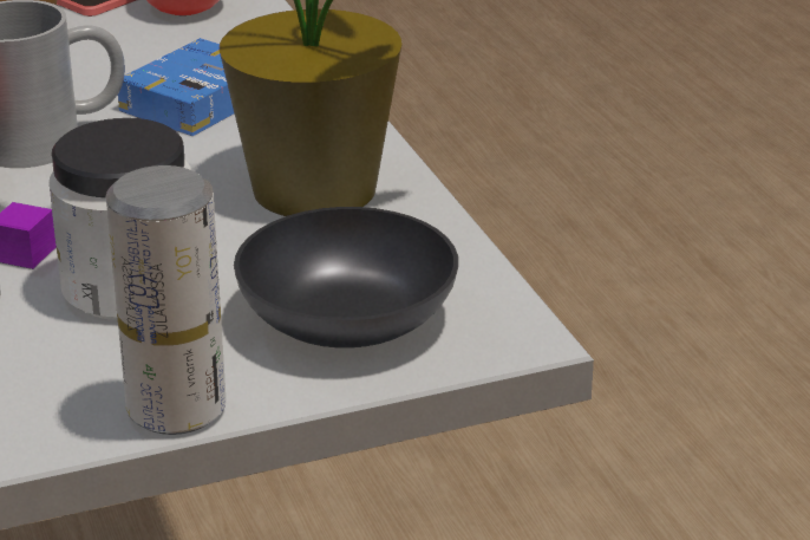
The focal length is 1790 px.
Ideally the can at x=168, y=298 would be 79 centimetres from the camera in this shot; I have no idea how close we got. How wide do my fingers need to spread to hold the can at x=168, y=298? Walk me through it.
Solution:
Distance from the camera ≈ 89.9 cm
Edges: (116, 303), (218, 296)
Apparent size = sqrt((218 - 116)^2 + (303 - 296)^2) = 102 px
Actual size = distance from the camera * apparent size / focal length = 89.9 * 102 / 1790 = 5.1 cm
